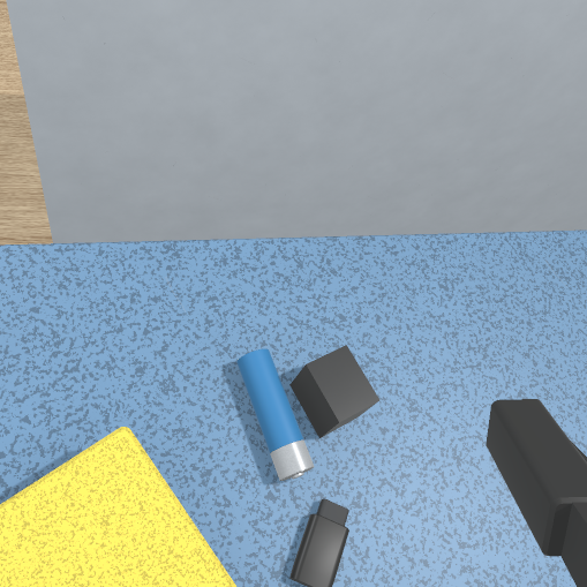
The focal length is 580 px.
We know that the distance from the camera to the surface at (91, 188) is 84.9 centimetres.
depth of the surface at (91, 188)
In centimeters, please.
The stated value is 84.9 centimetres.

